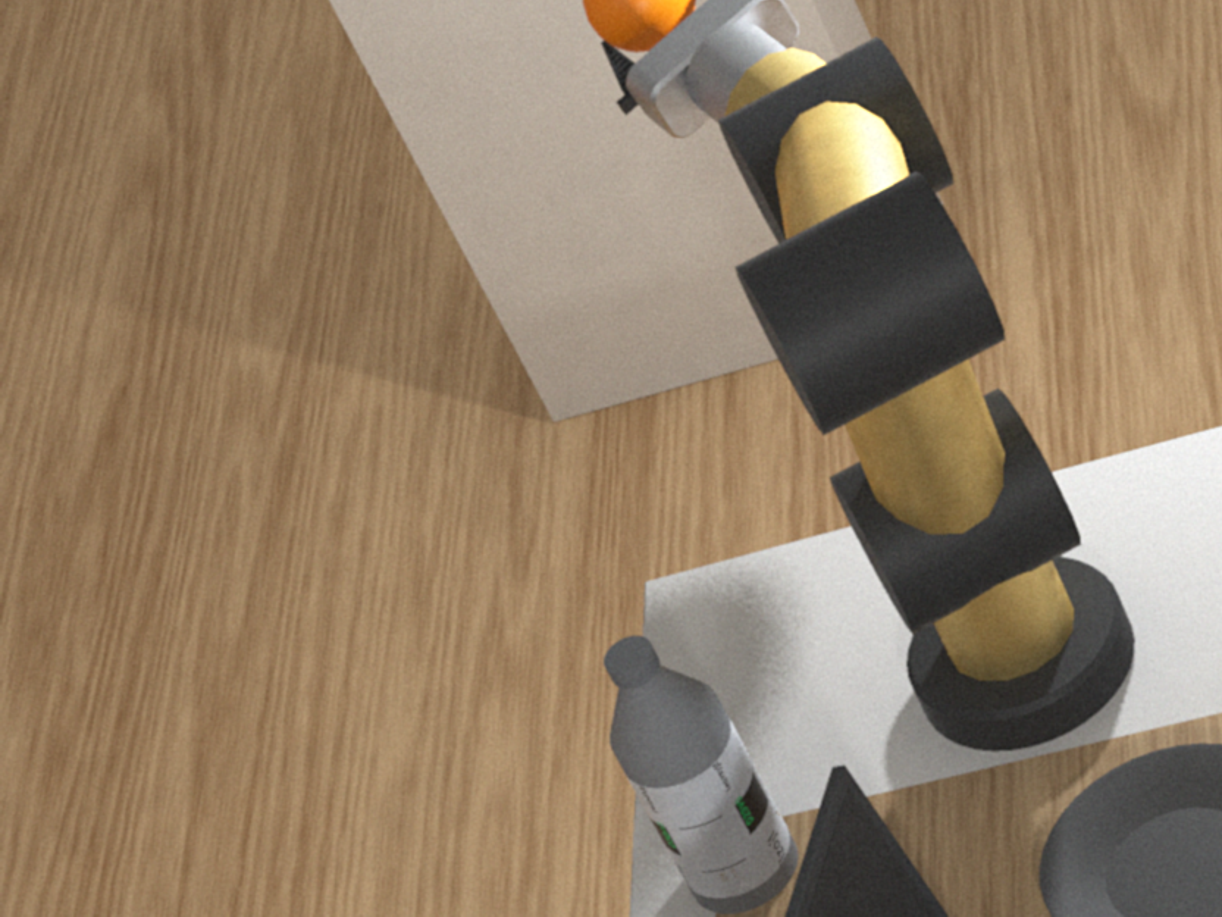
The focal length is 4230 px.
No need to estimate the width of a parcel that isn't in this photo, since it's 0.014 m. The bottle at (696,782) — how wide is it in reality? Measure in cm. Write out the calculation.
Distance ≈ 246.2 cm
Endpoints: (640, 799), (742, 744)
Size in the image = √((742 - 640)² + (799 - 744)²) = 116 px
True size = distance × size in the image / focal length = 246.2 × 116 / 4230 = 6.8 cm
